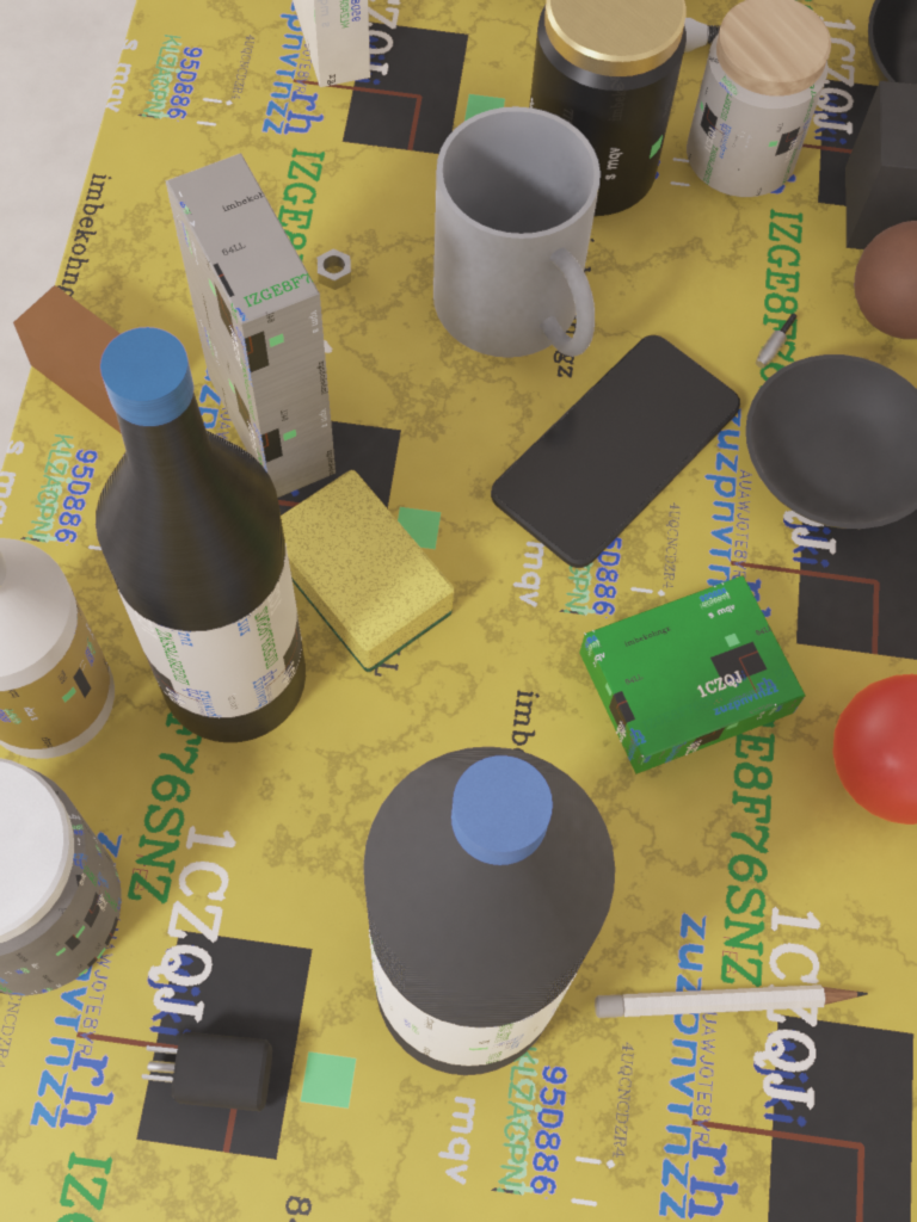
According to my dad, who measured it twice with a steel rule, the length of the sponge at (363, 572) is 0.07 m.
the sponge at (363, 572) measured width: 0.05 m.
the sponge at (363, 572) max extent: 0.07 m.
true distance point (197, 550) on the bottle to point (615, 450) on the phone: 0.24 m.
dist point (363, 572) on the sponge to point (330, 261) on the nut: 0.16 m.
